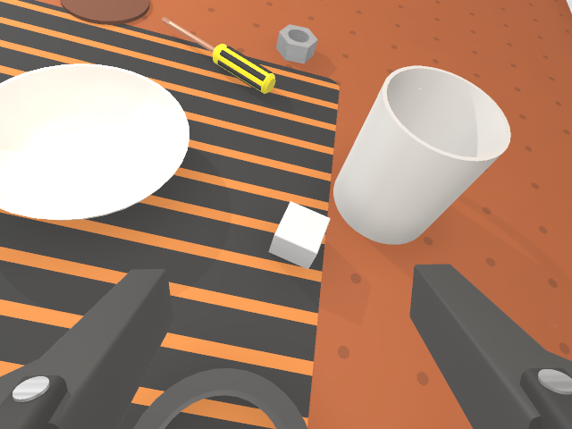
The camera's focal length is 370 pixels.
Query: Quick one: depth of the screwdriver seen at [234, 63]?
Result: Roughly 364mm.
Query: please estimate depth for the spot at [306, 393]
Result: Roughly 229mm.
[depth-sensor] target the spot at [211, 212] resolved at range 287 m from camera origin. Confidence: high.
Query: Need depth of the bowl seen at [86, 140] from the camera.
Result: Roughly 296mm.
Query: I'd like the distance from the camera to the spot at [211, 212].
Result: About 287mm, going by the photo. Is 287 m a typo?
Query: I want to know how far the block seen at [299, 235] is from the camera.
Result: Roughly 259mm.
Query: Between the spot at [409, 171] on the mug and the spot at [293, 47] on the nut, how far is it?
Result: Roughly 238mm.
